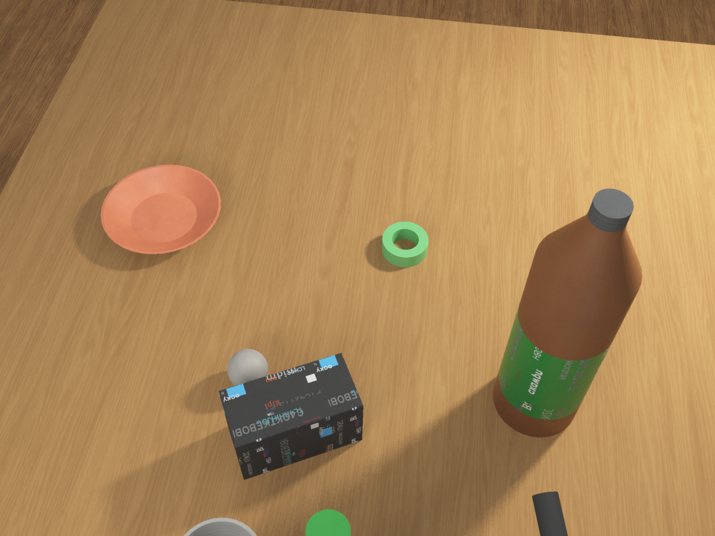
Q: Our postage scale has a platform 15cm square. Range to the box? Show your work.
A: Physical size ~ 12.5 cm
Edges: (230, 435), (358, 395)
Size in pixels = sqrt((358 - 230)**2 + (435 - 395)**2) = 134 px
Focal length ~ 800 px
Depth = focal length * physical size / size in pixels = 800 * 12.5 / 134 = 74.6 cm
